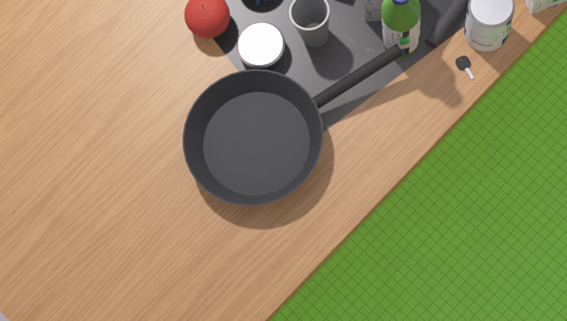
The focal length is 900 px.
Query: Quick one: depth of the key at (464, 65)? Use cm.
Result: about 154 centimetres
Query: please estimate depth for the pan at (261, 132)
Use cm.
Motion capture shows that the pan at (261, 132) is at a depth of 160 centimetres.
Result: 160 centimetres
